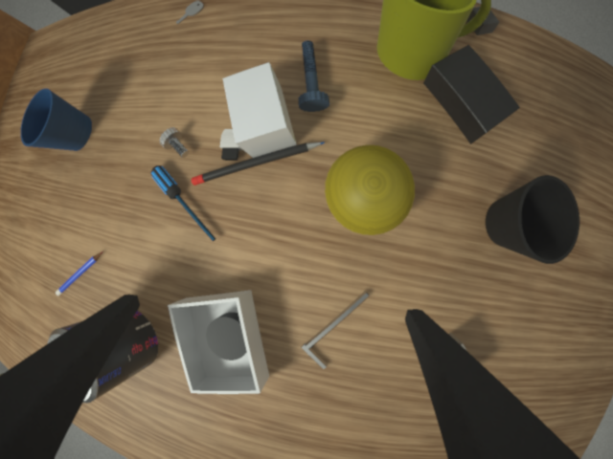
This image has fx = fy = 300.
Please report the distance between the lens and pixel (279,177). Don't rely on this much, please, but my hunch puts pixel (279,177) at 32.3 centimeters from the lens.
roughly 28 centimeters
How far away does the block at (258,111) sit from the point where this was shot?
roughly 23.2 centimeters
